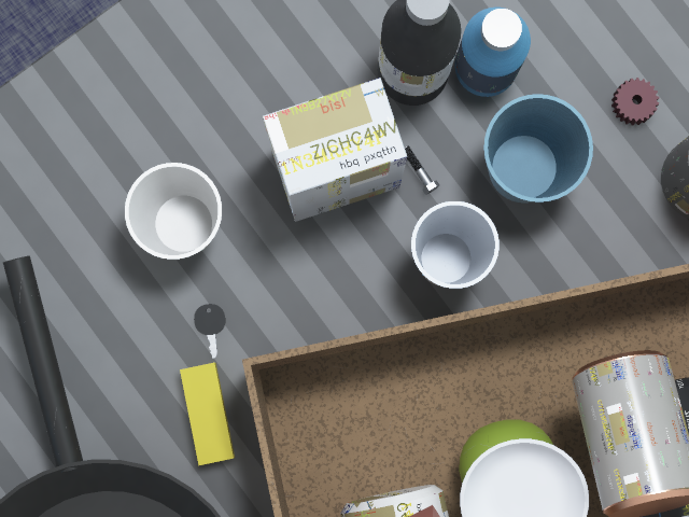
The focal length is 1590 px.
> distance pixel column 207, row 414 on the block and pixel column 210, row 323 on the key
8 cm
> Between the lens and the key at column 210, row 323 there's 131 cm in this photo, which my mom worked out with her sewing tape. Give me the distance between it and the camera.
131 cm
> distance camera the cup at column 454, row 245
132 cm
